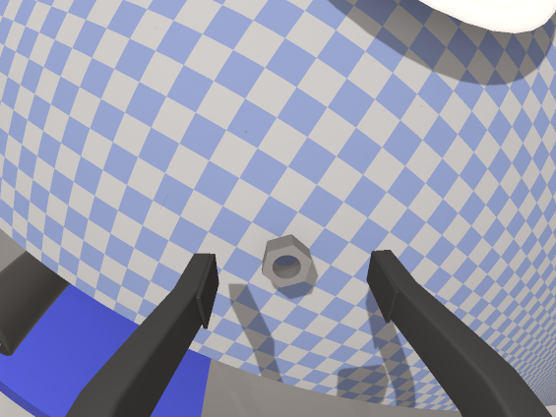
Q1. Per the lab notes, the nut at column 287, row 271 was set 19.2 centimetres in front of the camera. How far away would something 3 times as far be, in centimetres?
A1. 57.6 centimetres

